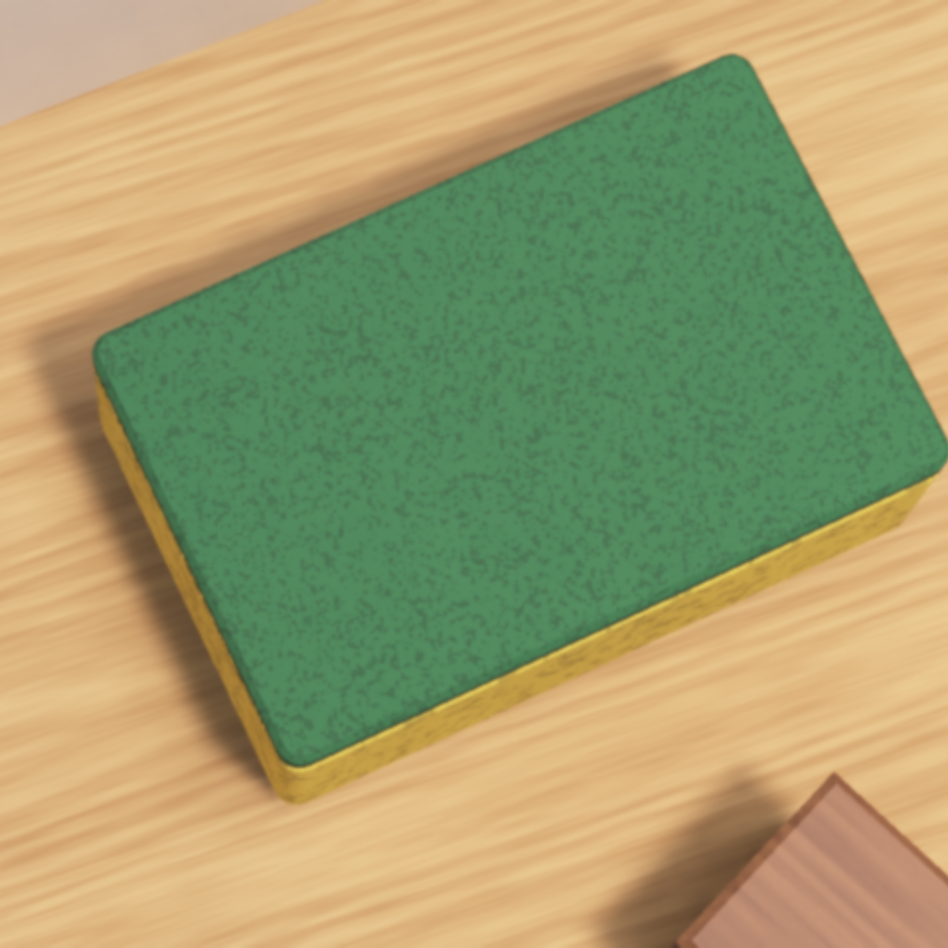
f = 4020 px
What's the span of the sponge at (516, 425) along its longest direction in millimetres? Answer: ~106 millimeters.
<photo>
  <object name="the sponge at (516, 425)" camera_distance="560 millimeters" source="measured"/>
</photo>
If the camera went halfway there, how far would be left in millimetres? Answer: 280 millimeters.
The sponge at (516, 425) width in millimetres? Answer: ~73 millimeters.
